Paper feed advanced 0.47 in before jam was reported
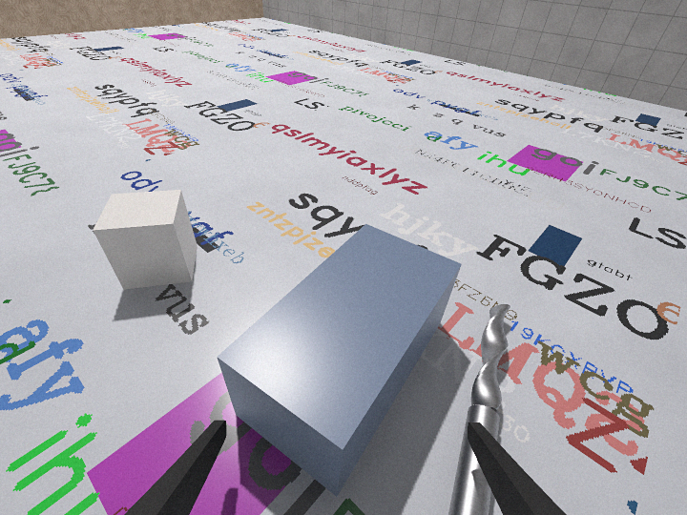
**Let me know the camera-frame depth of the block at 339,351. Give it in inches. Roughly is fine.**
5 in.

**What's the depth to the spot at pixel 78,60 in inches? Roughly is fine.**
21 in.

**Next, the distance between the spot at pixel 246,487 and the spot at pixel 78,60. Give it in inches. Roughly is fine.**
27 in.

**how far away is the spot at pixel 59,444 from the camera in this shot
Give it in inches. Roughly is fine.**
5 in.

